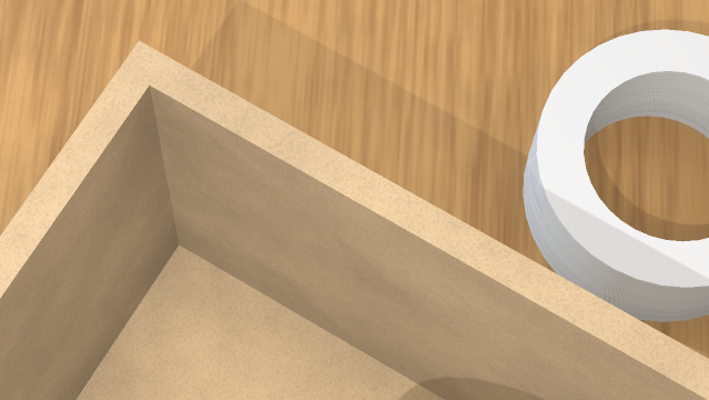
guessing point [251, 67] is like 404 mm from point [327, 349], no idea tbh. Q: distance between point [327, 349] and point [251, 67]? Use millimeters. 136 mm
